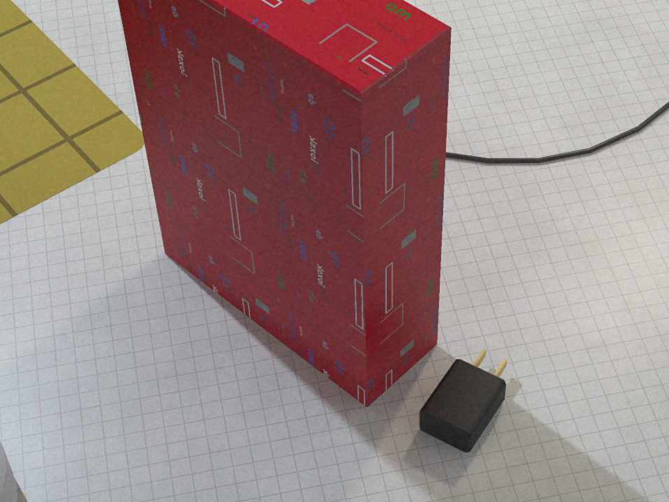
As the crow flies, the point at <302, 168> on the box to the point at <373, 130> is 58 millimeters.
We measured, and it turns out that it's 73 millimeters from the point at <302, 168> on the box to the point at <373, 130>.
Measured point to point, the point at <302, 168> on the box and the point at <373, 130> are 73 millimeters apart.
